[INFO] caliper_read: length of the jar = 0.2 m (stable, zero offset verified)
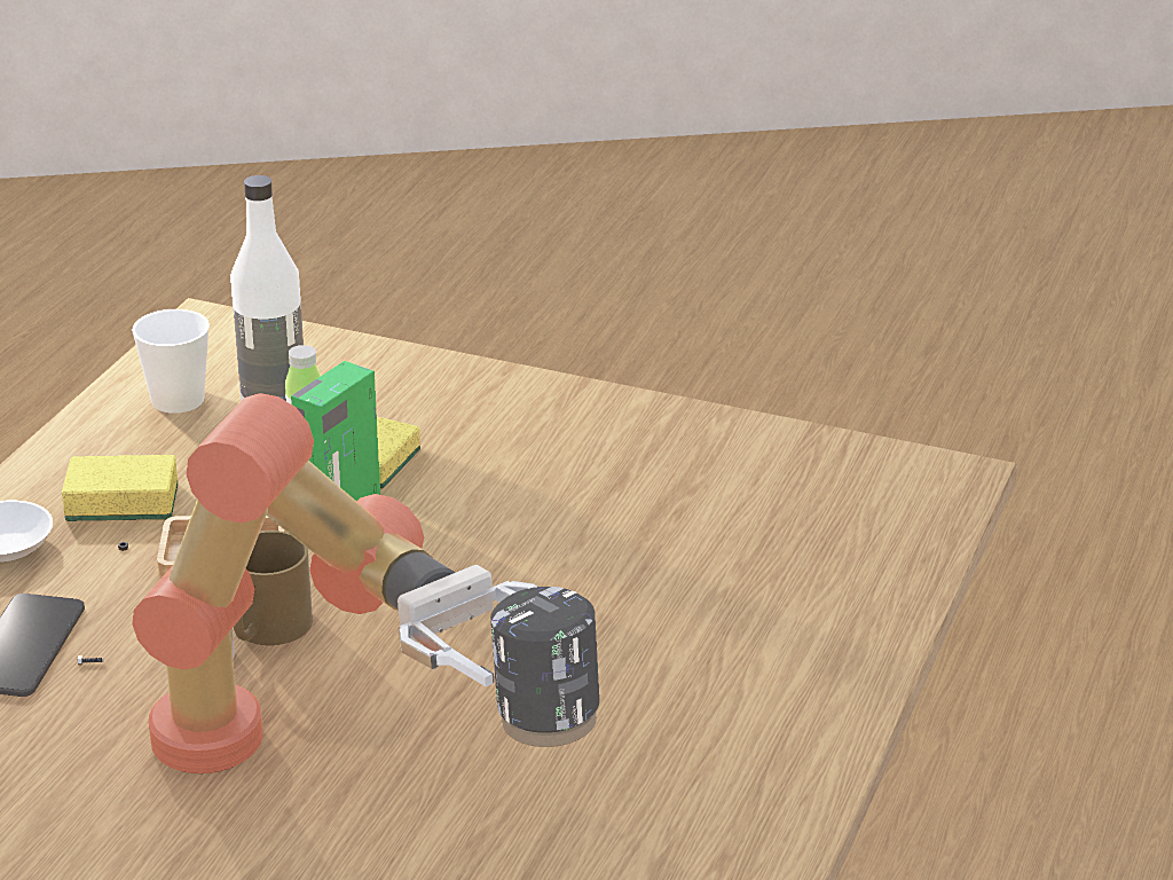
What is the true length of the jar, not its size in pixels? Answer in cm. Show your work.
True size = 20.0 cm (as stated)
There's nothing to calculate: the length is 20.0 cm.
